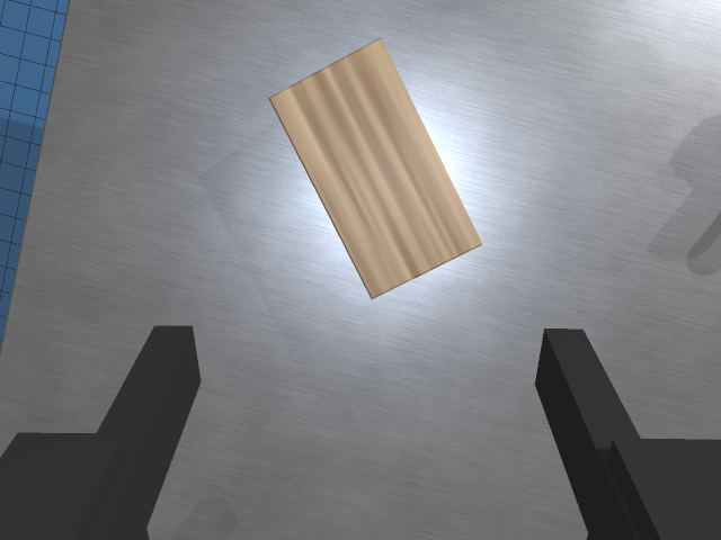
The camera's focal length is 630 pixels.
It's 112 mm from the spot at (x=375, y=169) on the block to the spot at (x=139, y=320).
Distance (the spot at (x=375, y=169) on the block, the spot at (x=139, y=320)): 112 mm
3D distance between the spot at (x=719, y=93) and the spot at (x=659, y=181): 36 mm
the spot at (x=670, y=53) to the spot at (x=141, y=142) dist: 192 mm
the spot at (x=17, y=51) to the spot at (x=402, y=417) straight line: 845 mm
